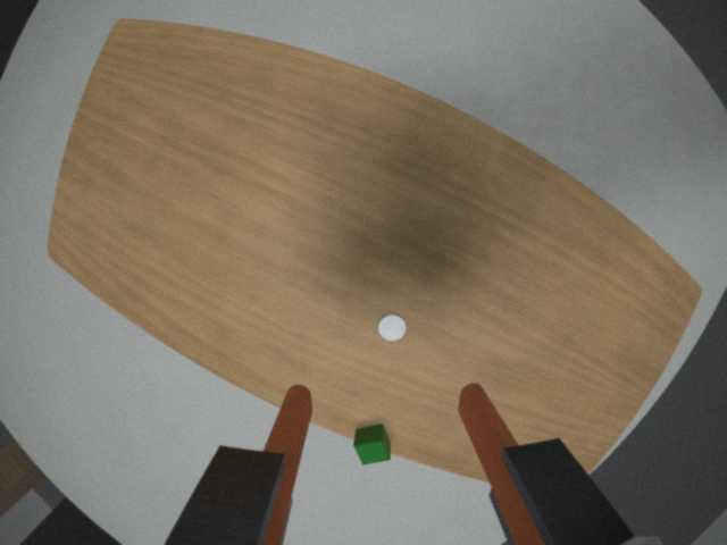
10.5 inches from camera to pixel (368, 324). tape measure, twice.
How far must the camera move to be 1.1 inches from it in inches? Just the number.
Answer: 9.4
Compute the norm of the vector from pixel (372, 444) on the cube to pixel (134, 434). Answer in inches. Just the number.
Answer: 12.7
